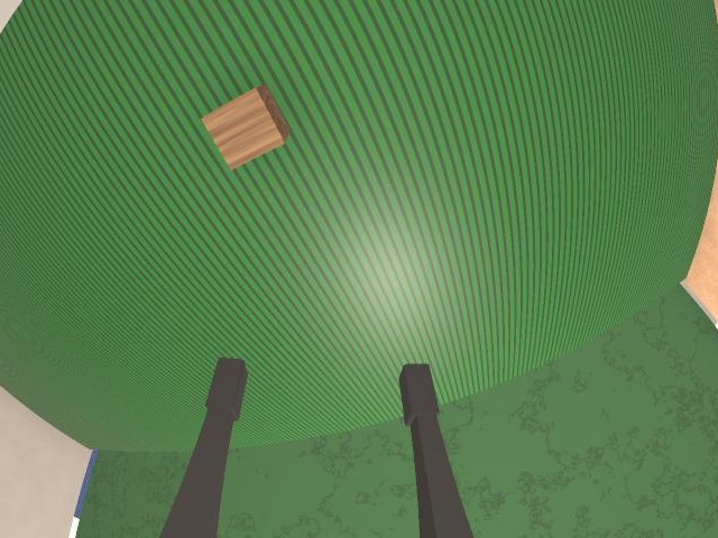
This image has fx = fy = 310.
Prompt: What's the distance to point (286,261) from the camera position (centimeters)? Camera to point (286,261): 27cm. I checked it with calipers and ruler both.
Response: 27cm

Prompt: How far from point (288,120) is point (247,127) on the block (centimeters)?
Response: Around 4.4cm

